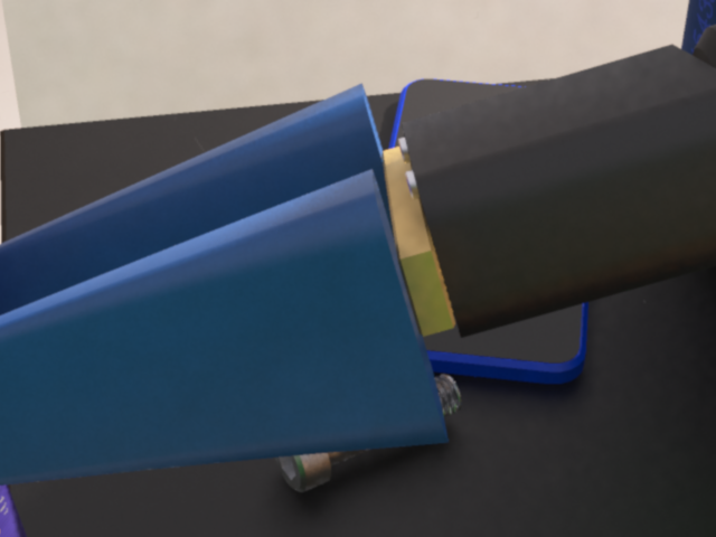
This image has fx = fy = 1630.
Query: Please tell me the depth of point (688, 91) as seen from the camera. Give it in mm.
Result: The camera is 273 millimetres from point (688, 91).
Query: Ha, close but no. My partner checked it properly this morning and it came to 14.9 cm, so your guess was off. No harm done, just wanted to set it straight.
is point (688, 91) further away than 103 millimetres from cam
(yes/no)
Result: yes
